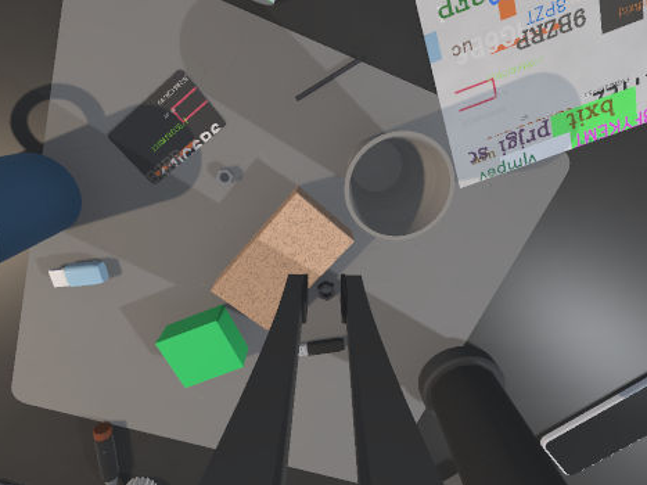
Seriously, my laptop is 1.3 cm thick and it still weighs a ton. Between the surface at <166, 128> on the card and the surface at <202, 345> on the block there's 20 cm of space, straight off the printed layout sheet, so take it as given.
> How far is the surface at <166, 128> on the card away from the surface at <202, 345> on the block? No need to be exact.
20 cm
